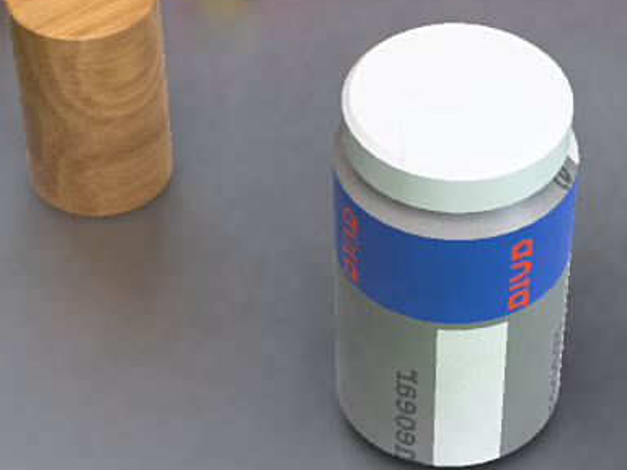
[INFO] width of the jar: 6 cm
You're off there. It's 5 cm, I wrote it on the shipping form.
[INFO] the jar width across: 5 cm
